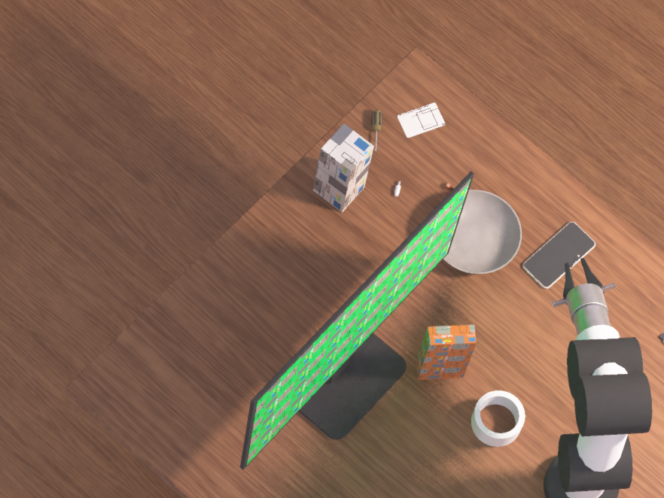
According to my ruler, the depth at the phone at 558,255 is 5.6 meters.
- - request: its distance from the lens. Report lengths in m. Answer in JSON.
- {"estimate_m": 5.6}
